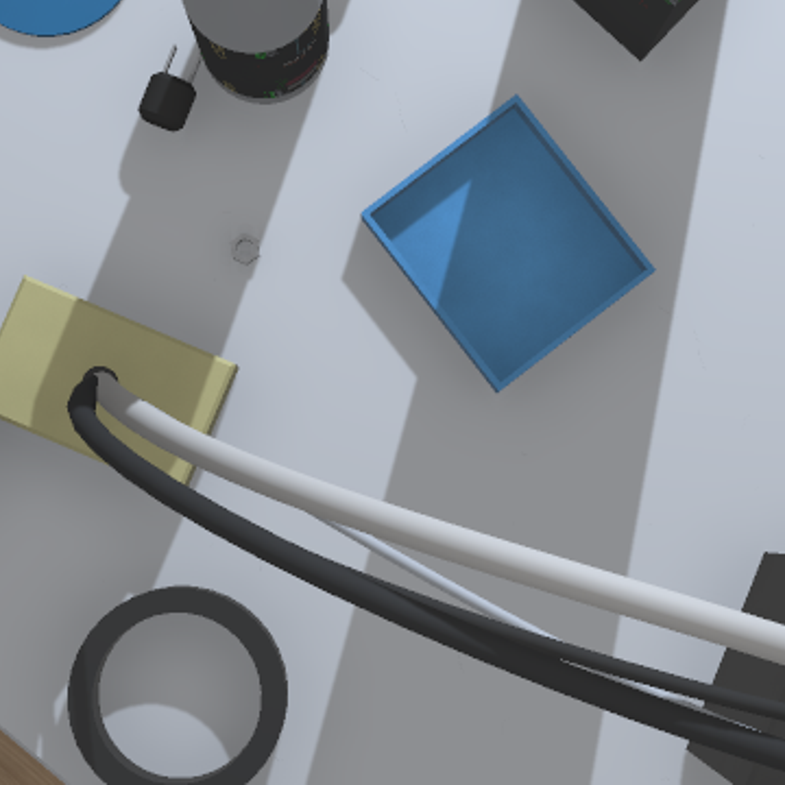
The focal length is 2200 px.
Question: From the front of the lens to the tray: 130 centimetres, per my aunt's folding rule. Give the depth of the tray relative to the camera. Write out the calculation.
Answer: Distance from the camera: about 130.0 cm (given)
So the depth is 130.0 cm.
